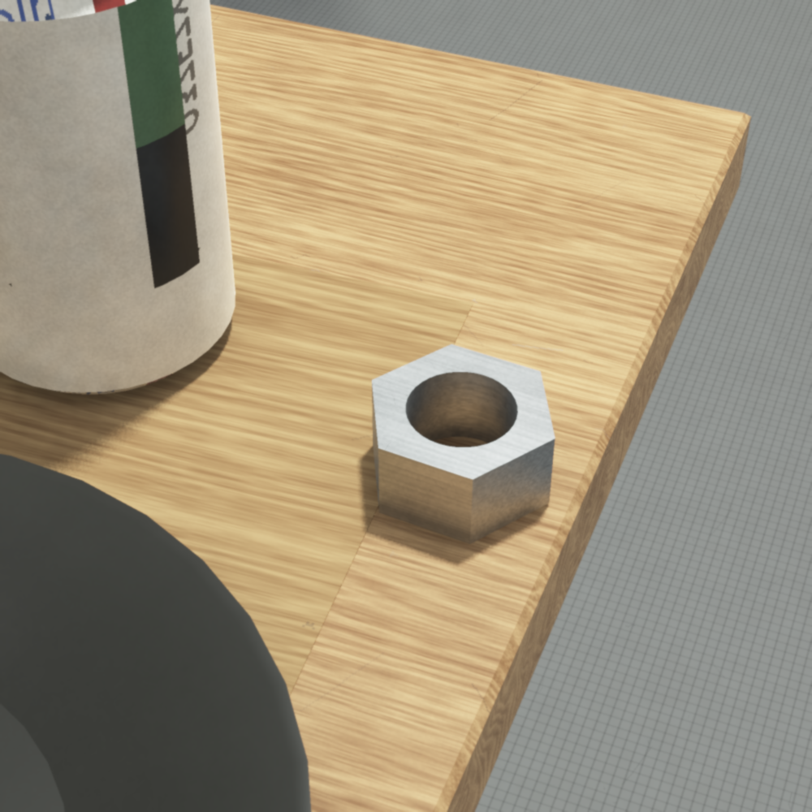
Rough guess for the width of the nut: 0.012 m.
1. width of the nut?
0.039 m
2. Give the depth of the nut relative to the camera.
About 0.34 m from the camera.
